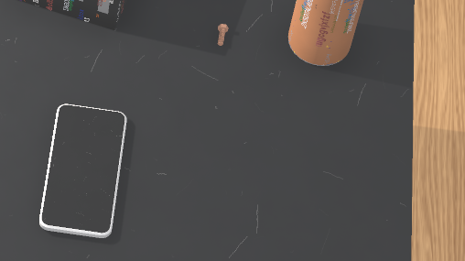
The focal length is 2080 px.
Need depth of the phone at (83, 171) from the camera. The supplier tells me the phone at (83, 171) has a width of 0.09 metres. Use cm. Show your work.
True size = 9.0 cm (from the question)
Edges: (47, 165), (118, 176)
Apparent size = sqrt((118 - 47)^2 + (176 - 165)^2) = 72 px
Depth = focal length * true size / apparent size = 2080 * 9.0 / 72 = 260.0 cm
